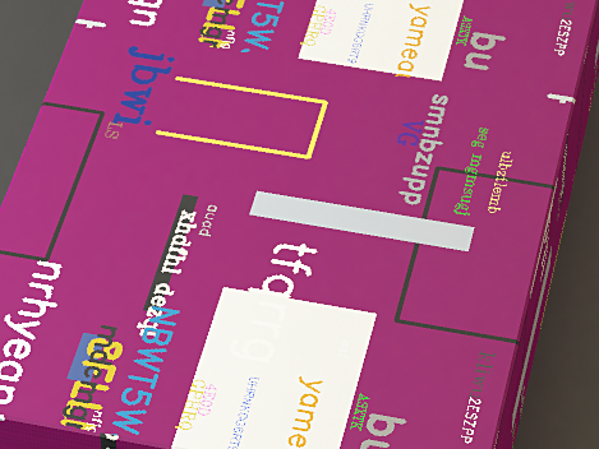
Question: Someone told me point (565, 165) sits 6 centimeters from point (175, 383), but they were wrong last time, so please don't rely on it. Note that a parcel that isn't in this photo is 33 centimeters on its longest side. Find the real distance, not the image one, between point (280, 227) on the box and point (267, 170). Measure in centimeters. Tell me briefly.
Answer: About 2.2 centimeters, straight-line.

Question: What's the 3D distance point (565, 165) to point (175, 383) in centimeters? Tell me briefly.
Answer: I get 14.8 centimeters.

